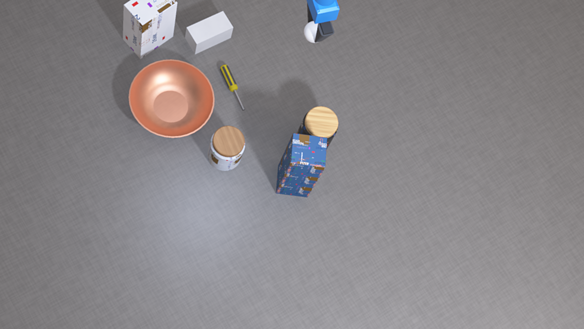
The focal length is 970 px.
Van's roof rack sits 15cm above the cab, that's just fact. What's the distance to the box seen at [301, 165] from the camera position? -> 197cm.
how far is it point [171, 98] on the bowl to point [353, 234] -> 51cm
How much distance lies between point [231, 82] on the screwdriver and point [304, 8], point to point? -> Just about 28cm.
